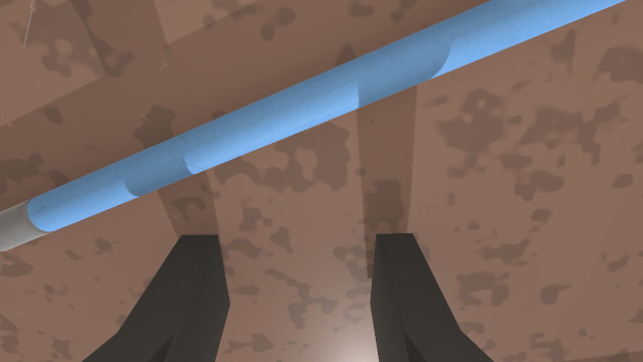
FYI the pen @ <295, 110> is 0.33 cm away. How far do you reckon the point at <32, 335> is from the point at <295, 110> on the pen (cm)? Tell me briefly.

Roughly 9.6 cm in a straight line.

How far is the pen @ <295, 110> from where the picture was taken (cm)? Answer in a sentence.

That 0.33 cm doesn't fit this picture. I'd estimate 5.9 cm.

